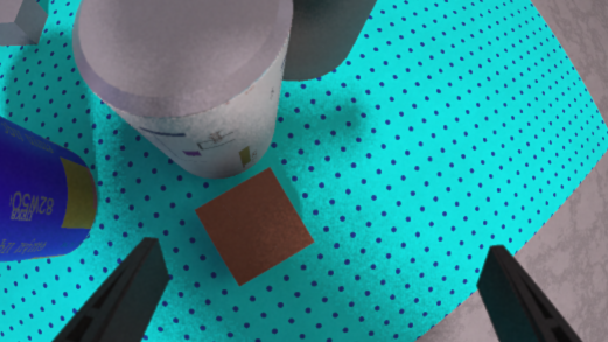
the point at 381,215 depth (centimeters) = 21
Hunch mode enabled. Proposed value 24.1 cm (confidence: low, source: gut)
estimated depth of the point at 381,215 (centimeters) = 21
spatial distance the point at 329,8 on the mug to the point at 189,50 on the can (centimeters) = 7.7
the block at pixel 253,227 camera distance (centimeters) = 16.1
